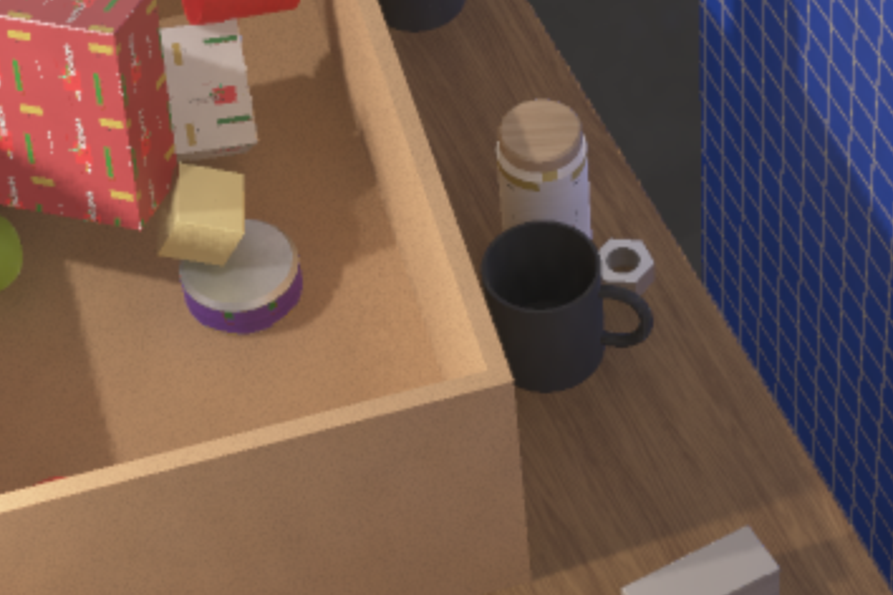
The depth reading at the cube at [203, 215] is 2.1m.
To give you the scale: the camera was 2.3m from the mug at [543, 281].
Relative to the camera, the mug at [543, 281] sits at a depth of 2.3m.
